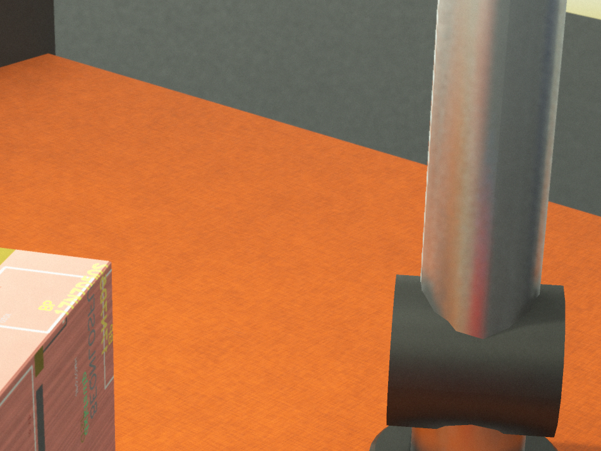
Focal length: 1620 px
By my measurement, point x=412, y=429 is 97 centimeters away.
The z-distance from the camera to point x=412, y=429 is 97 centimeters.
